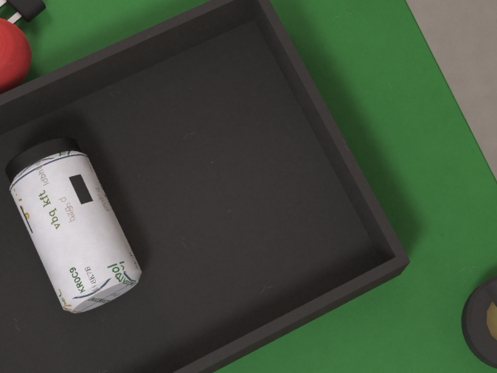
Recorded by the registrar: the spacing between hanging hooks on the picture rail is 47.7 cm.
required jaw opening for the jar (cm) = 7.3
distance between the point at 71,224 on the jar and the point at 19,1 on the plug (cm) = 25.2
